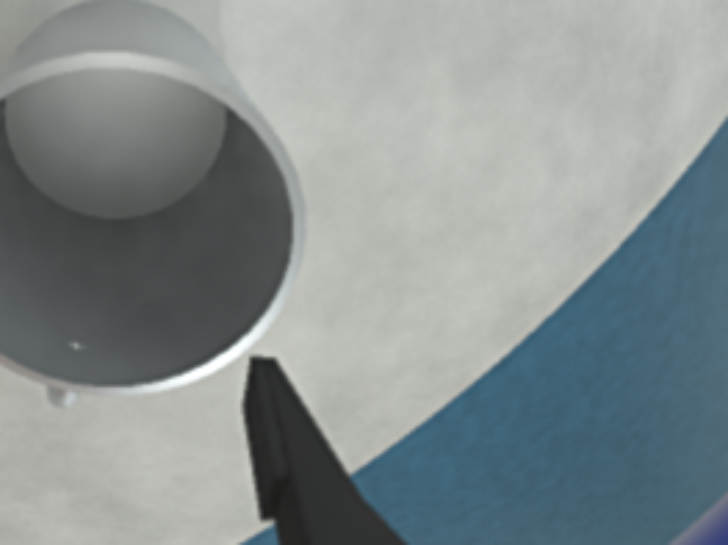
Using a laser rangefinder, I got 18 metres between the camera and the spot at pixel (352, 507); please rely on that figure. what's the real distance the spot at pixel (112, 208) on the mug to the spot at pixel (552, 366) Approximately 1.614 metres
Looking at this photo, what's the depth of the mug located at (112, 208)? Approximately 0.211 metres
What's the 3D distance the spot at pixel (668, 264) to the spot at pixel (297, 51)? Approximately 1.72 metres
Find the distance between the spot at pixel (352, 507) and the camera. I think there's been a mix-up: it looks like 0.082 metres, not 18 metres.
